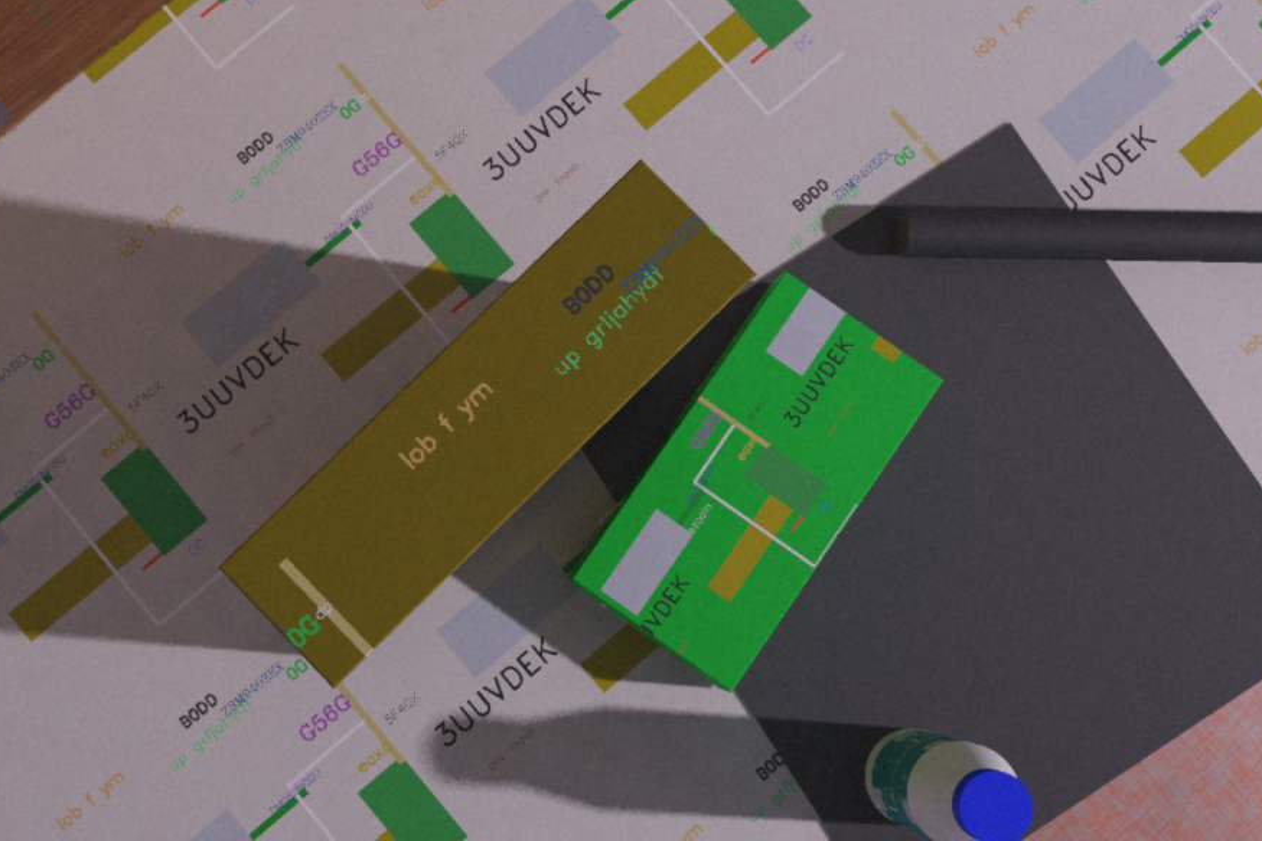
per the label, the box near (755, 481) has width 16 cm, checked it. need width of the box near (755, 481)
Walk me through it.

Actual span = 16.0 cm (your figure)
Answer: 16.0 cm
